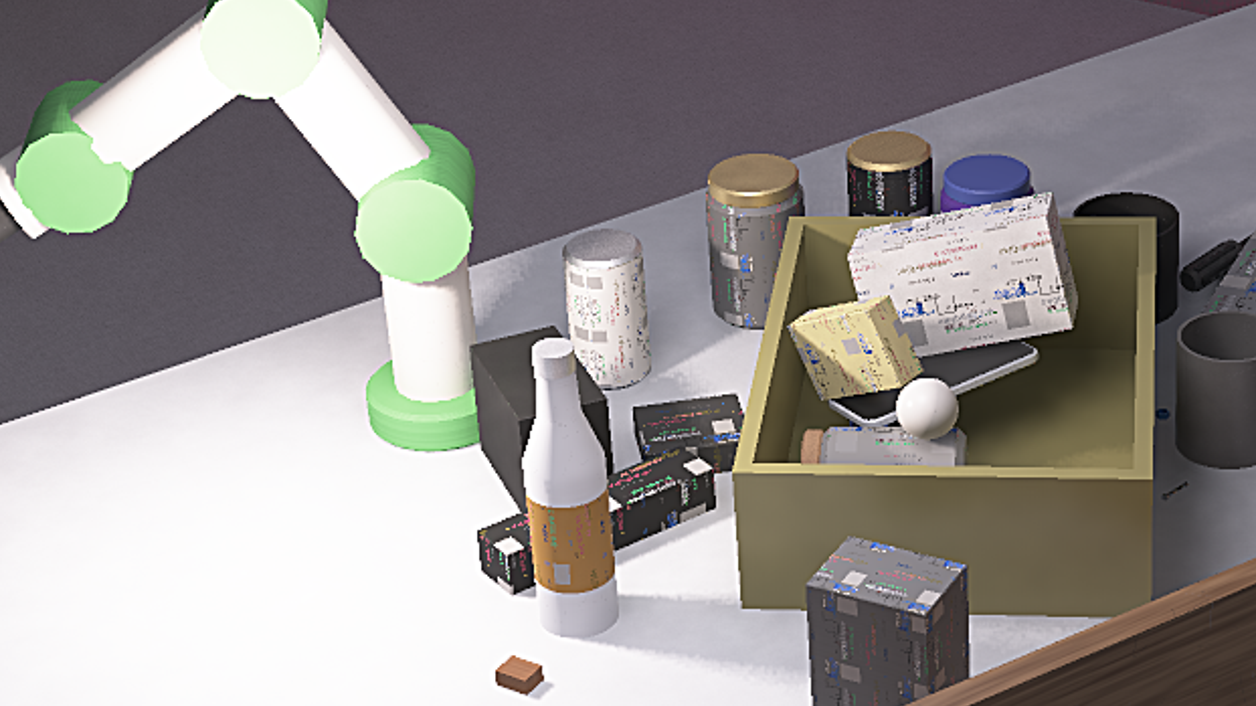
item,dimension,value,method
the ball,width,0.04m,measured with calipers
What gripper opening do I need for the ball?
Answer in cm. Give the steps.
Real size = 4.0 cm (your figure)
No estimate is needed, so the answer is 4.0 cm.
